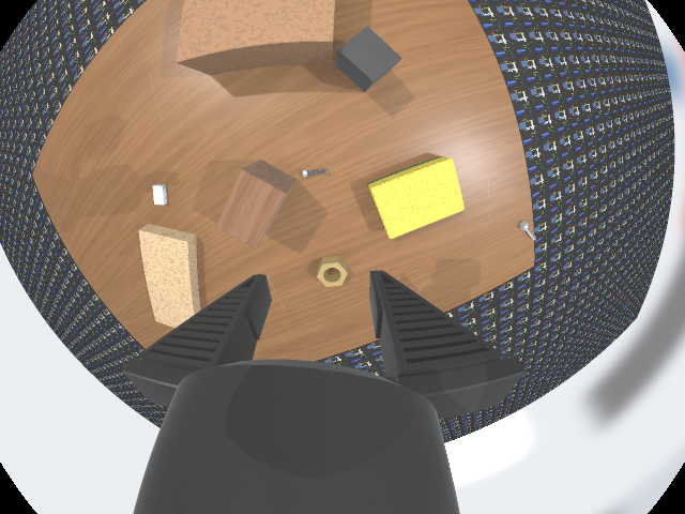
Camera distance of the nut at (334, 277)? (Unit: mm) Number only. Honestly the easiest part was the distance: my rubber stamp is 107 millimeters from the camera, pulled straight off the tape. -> 367
